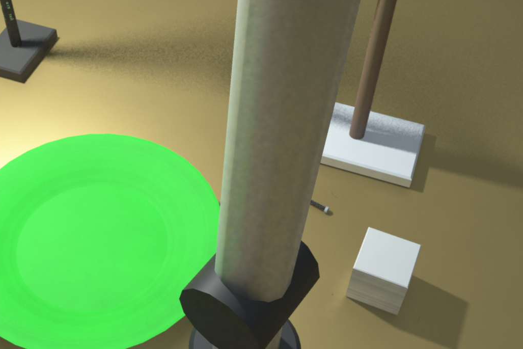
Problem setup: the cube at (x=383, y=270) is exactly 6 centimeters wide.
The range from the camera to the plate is 89 centimeters.
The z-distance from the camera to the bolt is 93 centimeters.
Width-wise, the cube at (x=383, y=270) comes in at 6 centimeters.
